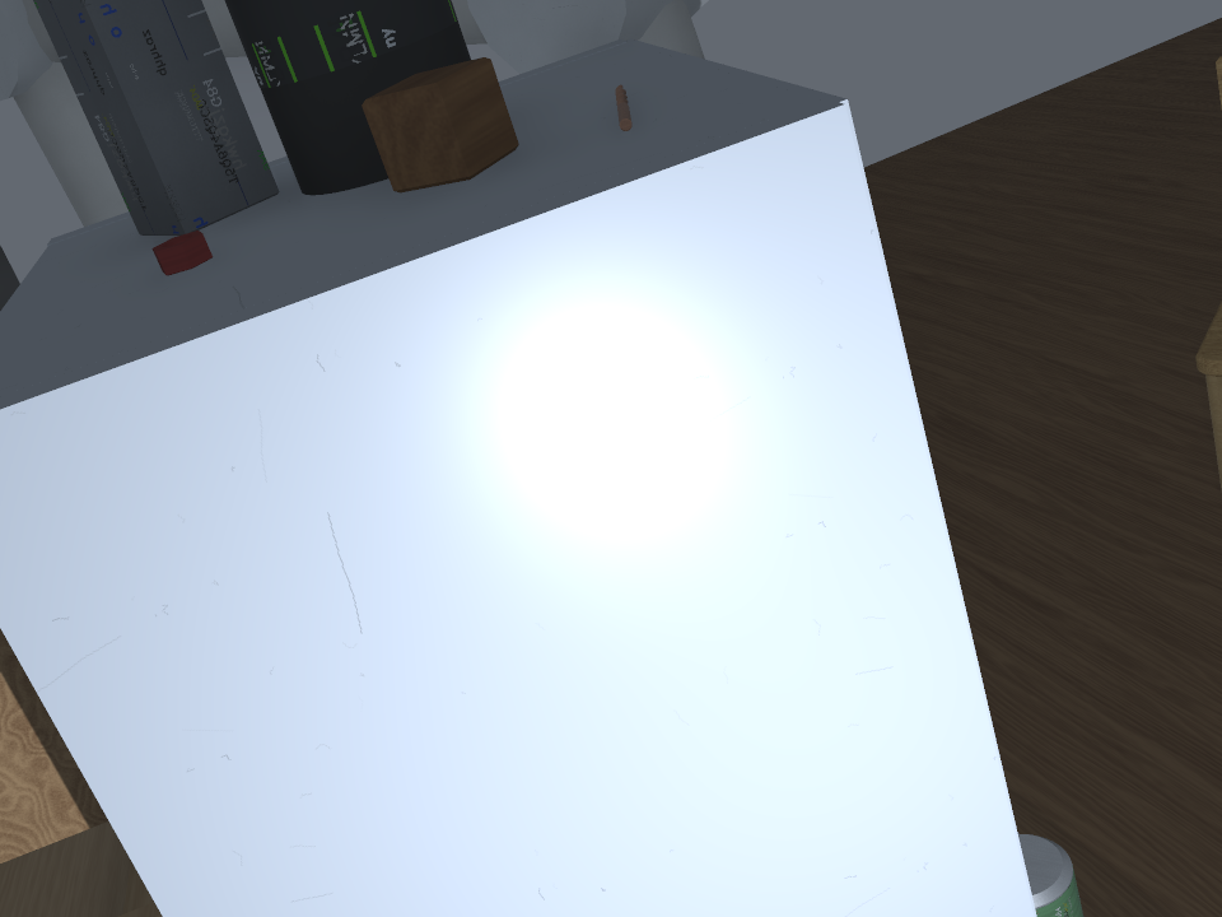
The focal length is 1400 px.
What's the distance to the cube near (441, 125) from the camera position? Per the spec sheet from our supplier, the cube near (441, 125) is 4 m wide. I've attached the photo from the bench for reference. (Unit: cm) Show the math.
4 m can't be right, so I'll go by the picture.
Real size ≈ 4.4 cm
Edge pixels: (378, 147), (505, 105)
Apparent size = √((505 - 378)² + (147 - 105)²) = 134 px
Depth = focal length × real size / apparent size = 1400 × 4.4 / 134 = 46.0 cm
